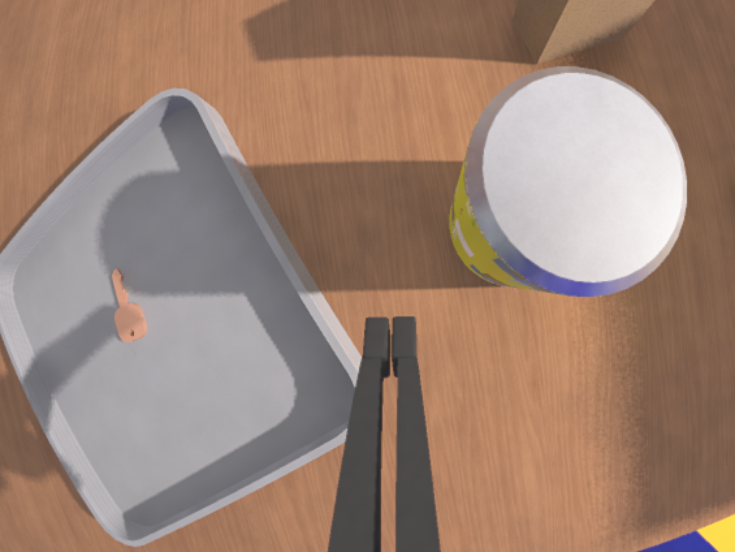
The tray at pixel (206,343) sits 24.7 centimetres from the camera.
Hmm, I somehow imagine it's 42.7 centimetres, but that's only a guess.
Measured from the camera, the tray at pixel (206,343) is 24.7 centimetres away.
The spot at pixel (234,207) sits 24.5 centimetres from the camera.
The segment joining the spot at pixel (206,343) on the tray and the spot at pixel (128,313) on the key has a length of 5.7 centimetres.
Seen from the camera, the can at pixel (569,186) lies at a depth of 10.6 centimetres.
